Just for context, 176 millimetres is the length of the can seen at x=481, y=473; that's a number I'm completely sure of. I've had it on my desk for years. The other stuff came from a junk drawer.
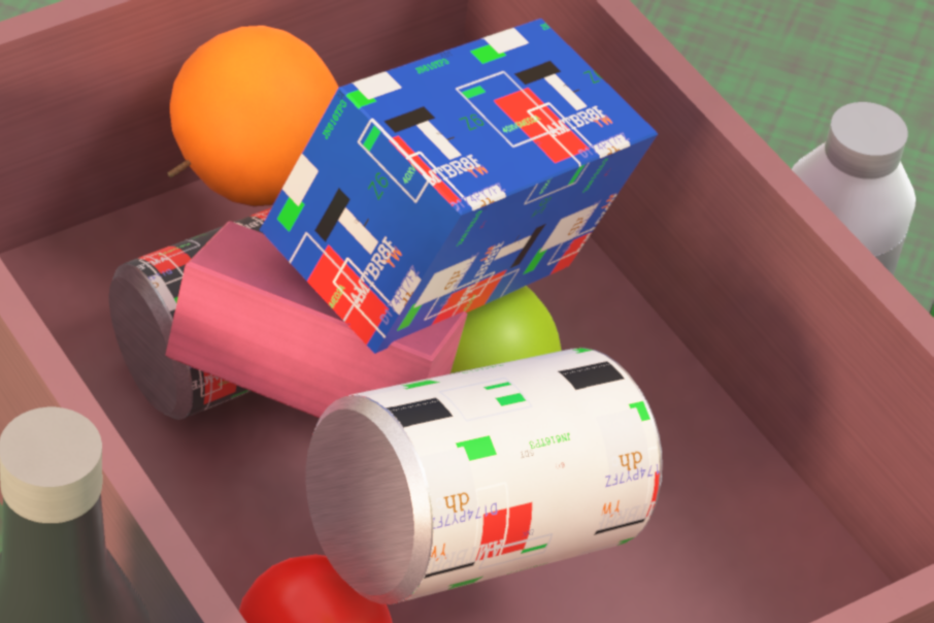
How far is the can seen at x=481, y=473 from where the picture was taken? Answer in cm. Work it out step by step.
Physical span = 17.6 cm (as stated)
Edges: (310, 515), (655, 425)
Apparent span = √((655 − 310)² + (515 − 425)²) = 357 px
Focal length ≈ 2680 px
Distance from the camera = focal length × physical span ÷ apparent span = 2680 × 17.6 ÷ 357 = 132.1 cm
